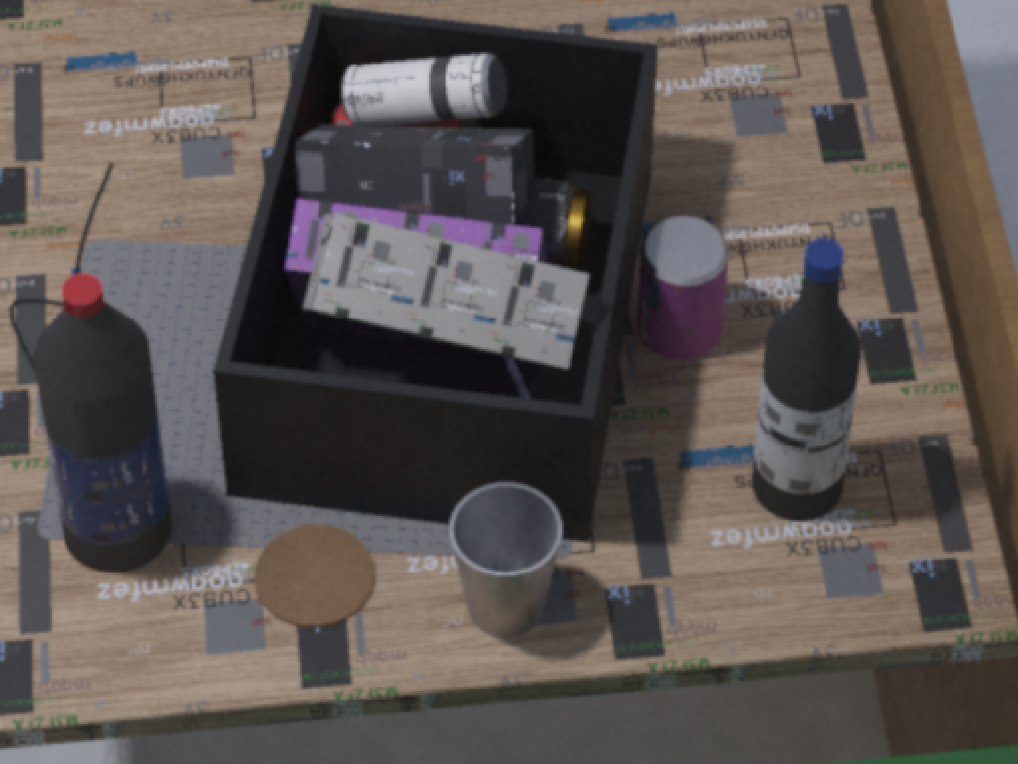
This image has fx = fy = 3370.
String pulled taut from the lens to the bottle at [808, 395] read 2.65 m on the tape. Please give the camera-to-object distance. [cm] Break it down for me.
Distance ≈ 265.0 cm (as stated)
No estimate is needed, so the answer is 265.0 cm.
